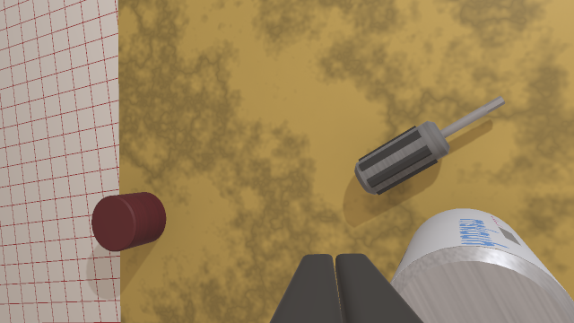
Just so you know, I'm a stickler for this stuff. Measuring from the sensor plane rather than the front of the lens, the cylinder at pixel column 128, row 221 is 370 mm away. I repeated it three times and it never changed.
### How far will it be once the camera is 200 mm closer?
170 mm

